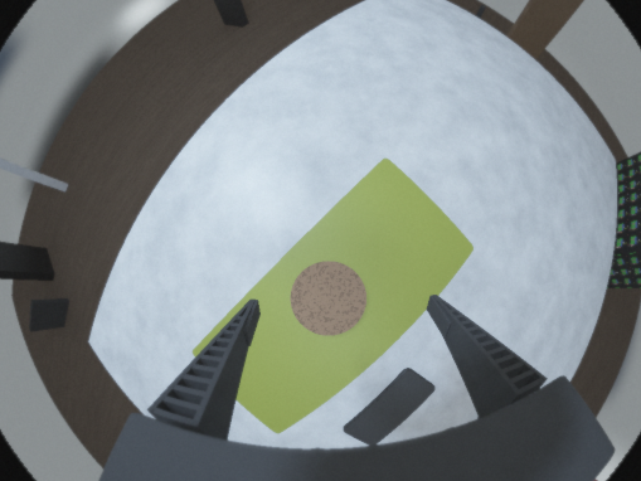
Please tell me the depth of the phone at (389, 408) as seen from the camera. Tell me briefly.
I'd say 11in.
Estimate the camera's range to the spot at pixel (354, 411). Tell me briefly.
I'd say 11.4in.
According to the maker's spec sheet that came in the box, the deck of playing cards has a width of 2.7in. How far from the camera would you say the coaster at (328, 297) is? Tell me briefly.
About 12.1in from the camera.
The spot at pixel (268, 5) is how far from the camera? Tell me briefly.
Roughly 60.1in from the viewpoint.
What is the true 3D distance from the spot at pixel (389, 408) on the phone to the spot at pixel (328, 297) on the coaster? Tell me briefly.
Straight line: 8.1in.
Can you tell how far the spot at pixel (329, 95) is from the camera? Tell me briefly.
Depth: 13.8in.
